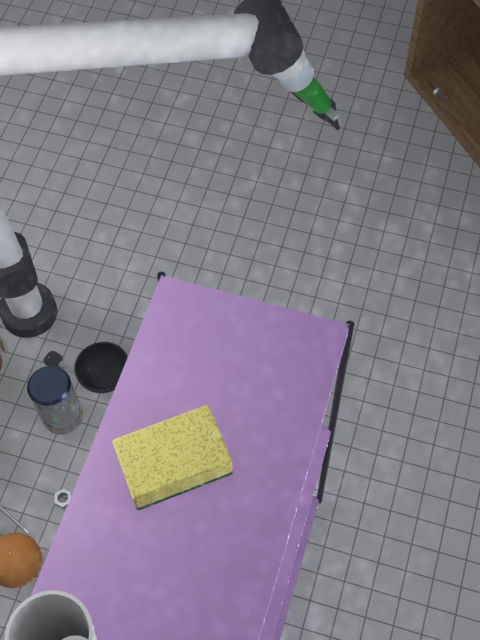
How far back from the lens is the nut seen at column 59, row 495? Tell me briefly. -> Roughly 148.3 centimeters.
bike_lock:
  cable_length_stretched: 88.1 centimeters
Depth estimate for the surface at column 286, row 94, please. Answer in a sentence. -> That's 187.1 centimeters.
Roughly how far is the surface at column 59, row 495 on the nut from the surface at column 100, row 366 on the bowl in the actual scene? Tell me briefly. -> About 22.6 centimeters, straight-line.
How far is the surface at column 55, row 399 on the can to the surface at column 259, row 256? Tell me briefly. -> Close to 46.3 centimeters.
